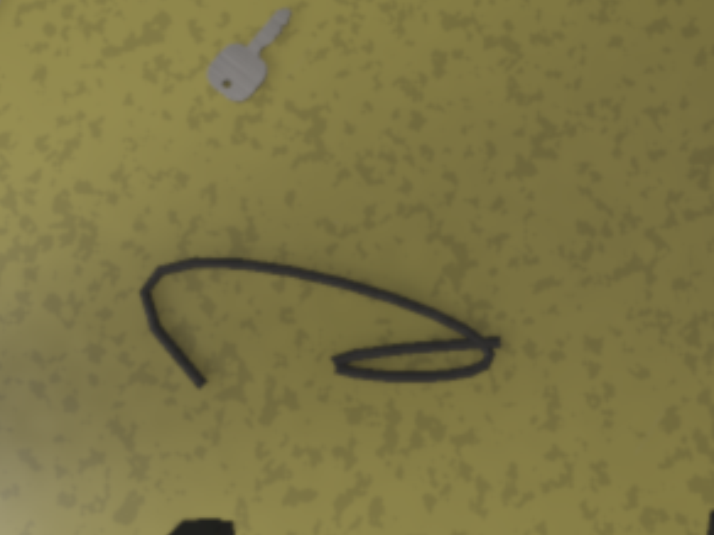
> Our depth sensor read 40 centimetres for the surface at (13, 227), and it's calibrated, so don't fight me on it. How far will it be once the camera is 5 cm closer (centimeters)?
35 cm
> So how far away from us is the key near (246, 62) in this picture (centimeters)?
38.9 cm
